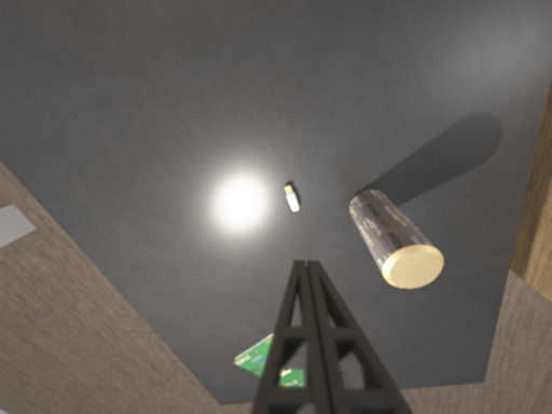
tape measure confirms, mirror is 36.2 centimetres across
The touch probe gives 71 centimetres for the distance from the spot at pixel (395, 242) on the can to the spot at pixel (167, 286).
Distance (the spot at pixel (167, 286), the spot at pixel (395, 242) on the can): 71 centimetres
